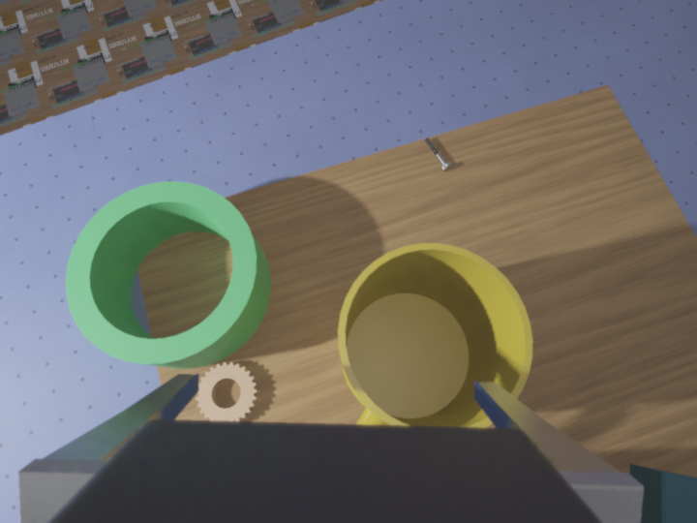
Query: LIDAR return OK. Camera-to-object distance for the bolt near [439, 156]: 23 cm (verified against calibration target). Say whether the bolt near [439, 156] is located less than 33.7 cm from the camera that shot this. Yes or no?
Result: yes
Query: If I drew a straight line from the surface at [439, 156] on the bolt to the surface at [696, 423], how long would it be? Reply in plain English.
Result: It comes to 16.8 cm.
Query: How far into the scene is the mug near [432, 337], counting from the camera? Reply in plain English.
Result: It's 20.4 cm away.
